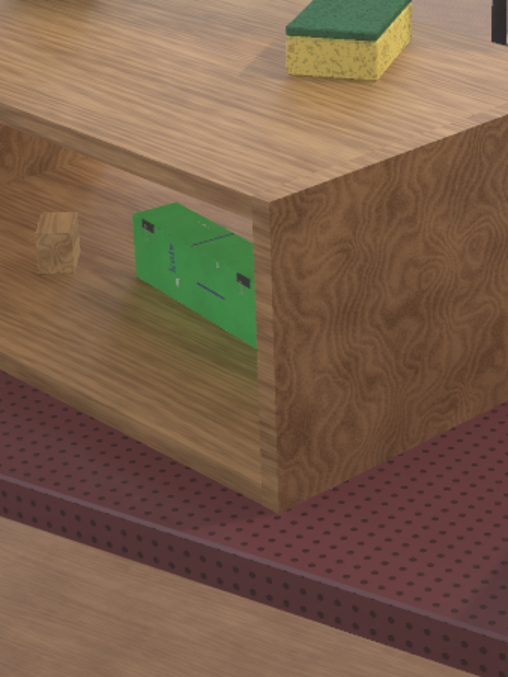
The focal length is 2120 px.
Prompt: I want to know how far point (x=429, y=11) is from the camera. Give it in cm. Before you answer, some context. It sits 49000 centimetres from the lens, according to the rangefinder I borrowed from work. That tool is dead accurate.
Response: It looks closer to 453.6 centimetres, so I'd double-check that 49000 centimetres.

